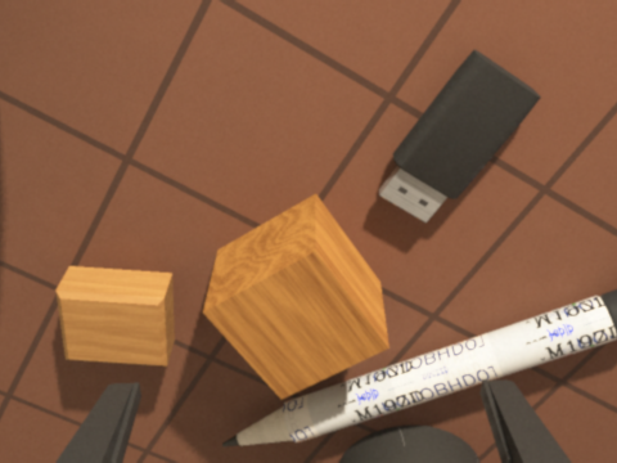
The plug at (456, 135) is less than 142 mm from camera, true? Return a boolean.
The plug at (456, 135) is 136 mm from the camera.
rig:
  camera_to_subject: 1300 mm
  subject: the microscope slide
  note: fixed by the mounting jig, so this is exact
True
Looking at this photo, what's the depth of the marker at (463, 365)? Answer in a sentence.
The depth is 163 mm.
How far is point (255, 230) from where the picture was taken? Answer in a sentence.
The camera is 154 mm from point (255, 230).
